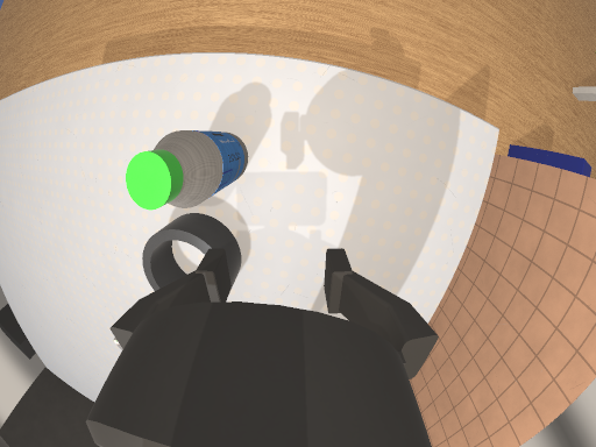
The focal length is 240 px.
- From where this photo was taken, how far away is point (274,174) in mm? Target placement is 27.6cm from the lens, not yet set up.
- 222 millimetres
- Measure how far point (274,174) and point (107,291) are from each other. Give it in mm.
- 326 millimetres
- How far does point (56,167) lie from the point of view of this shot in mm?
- 217 millimetres
